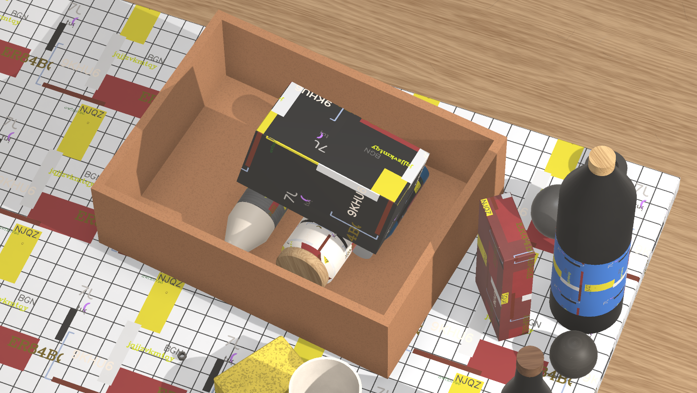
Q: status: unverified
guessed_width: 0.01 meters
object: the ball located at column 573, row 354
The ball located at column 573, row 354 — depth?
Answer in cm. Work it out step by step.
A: Actual size ≈ 5.6 cm
Opposite edges: (556, 337), (590, 371)
Size in the image = √((590 - 556)² + (371 - 337)²) = 48 px
Focal length ≈ 2880 px
Distance from the camera = focal length · actual size / size in the image = 2880 · 5.6 / 48 = 336.0 cm
